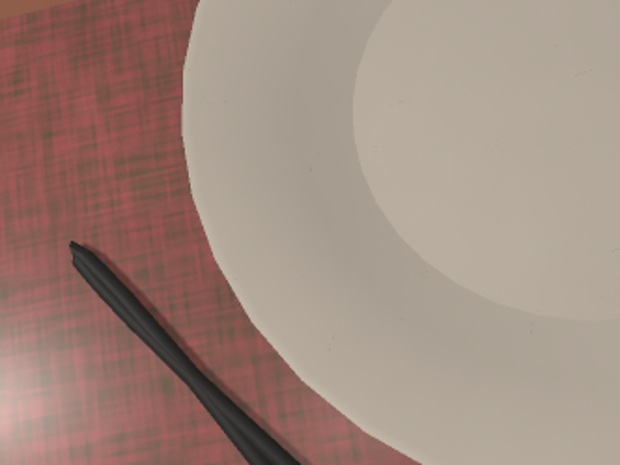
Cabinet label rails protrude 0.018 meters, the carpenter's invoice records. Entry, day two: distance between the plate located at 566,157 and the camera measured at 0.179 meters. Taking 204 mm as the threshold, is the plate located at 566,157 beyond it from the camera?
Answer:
No.
